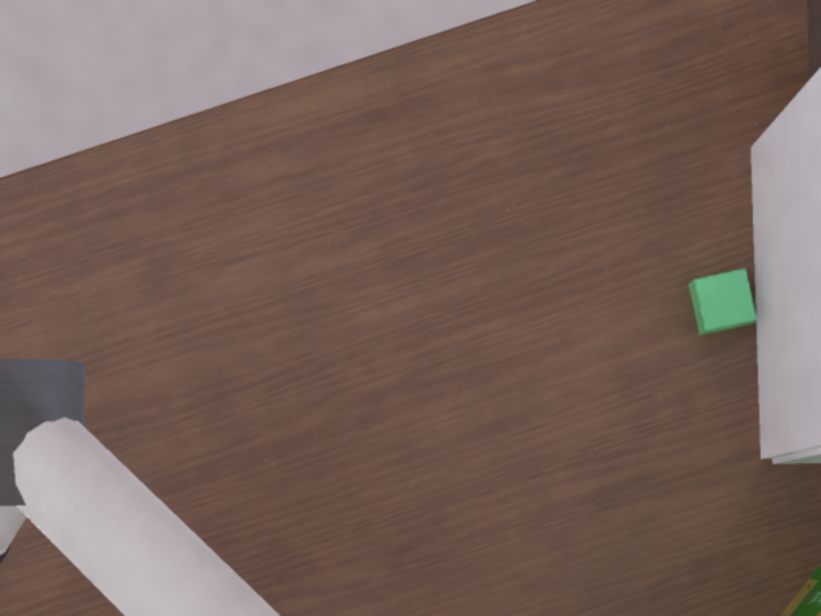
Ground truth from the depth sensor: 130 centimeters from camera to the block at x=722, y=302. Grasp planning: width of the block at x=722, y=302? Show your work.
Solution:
Distance = 130.0 cm (your figure)
Edges: (694, 308), (751, 295)
Apparent size = √((751 − 694)² + (308 − 295)²) = 58 px
Focal length ≈ 2710 px
True size = distance × apparent size / focal length = 130.0 × 58 / 2710 = 2.8 cm
